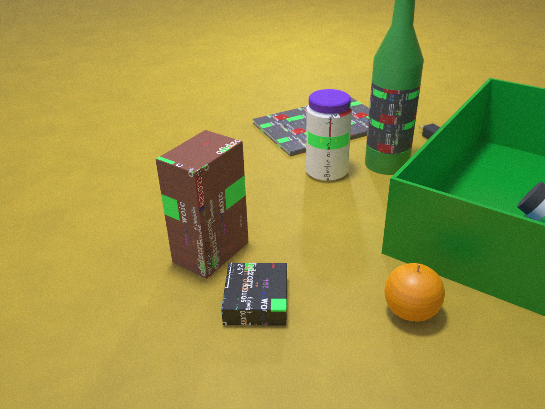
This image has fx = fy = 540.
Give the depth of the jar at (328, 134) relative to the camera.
approximately 84.3 cm

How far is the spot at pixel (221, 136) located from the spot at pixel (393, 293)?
approximately 28.6 cm

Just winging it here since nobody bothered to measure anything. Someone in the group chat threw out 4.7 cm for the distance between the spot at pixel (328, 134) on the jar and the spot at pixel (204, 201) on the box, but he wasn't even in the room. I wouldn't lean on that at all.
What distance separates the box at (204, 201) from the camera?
approximately 64.8 cm

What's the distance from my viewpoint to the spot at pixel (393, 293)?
approximately 61.2 cm

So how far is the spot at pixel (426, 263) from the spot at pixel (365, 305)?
approximately 10.7 cm

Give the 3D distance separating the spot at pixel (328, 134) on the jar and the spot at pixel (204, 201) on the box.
approximately 27.8 cm

